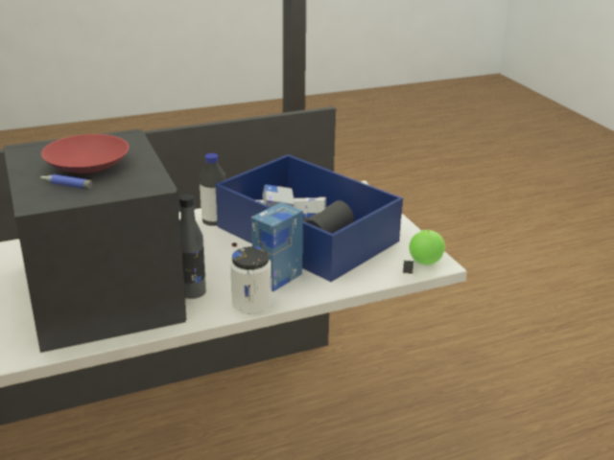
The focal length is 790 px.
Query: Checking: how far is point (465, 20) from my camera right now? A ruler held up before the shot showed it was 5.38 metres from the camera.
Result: 5.38 metres
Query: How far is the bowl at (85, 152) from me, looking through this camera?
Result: 1.64 metres
